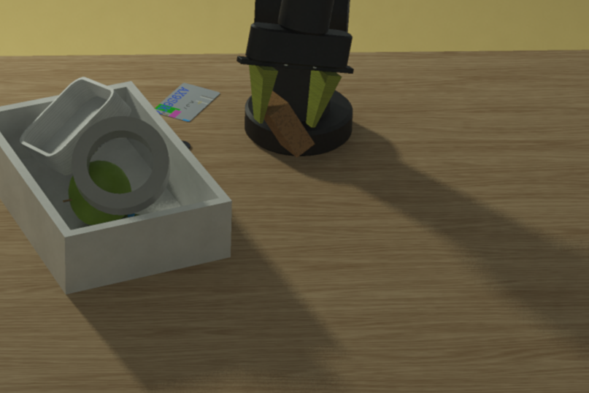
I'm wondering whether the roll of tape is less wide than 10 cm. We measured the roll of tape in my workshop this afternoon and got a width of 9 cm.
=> Yep
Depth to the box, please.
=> Around 212 cm
